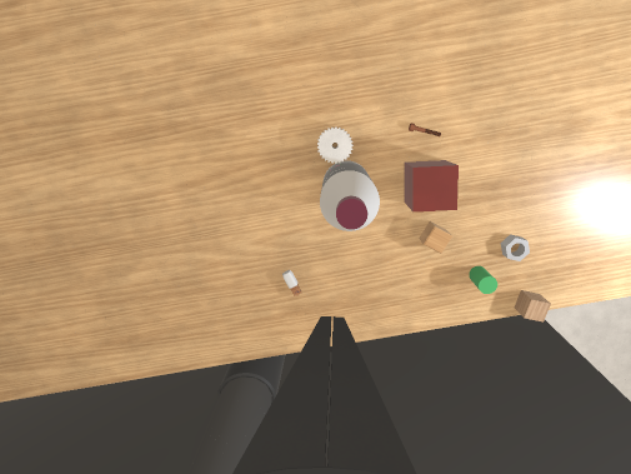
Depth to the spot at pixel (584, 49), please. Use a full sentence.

Seen from the camera, the spot at pixel (584, 49) lies at a depth of 423 mm.

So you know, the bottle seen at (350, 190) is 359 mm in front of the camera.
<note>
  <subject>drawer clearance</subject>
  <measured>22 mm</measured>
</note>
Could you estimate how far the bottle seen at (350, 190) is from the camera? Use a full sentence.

The depth of the bottle seen at (350, 190) is 359 mm.

